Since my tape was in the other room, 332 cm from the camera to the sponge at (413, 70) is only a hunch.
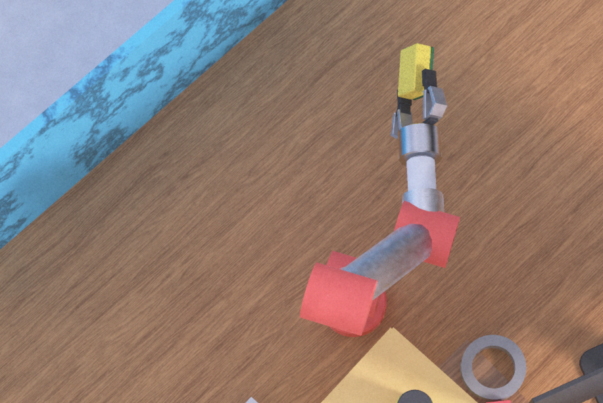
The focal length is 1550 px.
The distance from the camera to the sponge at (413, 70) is 268 cm.
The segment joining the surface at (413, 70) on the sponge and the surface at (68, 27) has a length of 127 cm.
